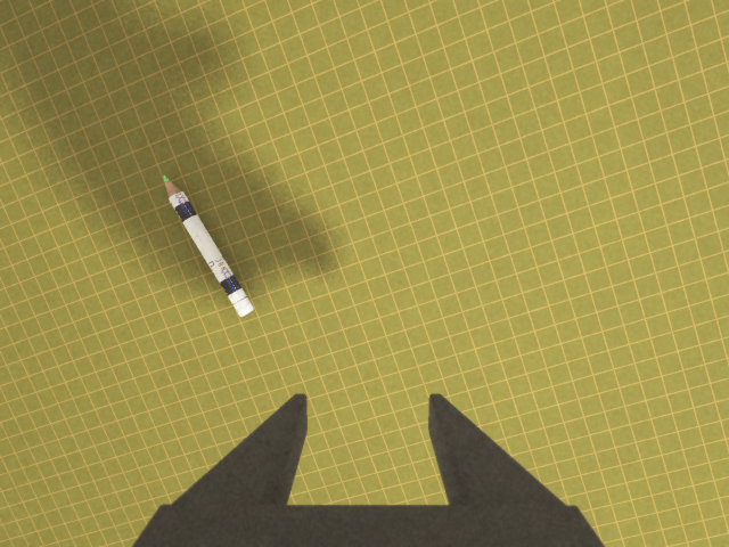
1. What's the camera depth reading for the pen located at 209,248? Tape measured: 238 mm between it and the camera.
238 mm.
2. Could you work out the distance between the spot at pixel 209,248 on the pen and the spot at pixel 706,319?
245 mm.
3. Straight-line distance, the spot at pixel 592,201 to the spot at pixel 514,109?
57 mm.
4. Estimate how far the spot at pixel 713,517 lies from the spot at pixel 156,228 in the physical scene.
324 mm.
